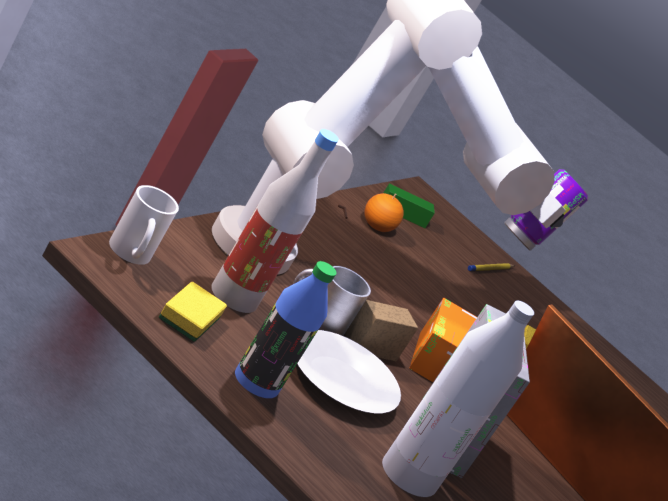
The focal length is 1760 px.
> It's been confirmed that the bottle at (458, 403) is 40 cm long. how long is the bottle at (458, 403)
It's 40 cm, as stated.
